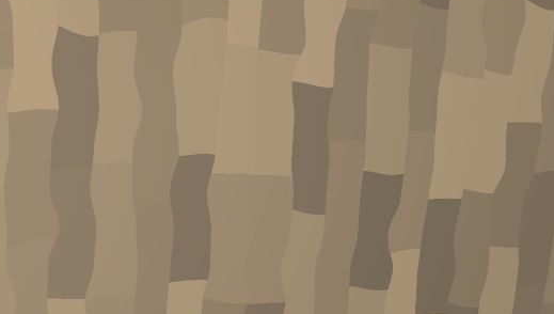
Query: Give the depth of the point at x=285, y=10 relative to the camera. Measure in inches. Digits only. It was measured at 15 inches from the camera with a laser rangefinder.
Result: 15
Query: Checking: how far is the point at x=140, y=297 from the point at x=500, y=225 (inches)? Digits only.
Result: 12.7
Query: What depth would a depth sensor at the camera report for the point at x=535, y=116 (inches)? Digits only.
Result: 17.4
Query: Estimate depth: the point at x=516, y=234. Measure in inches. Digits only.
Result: 17.8
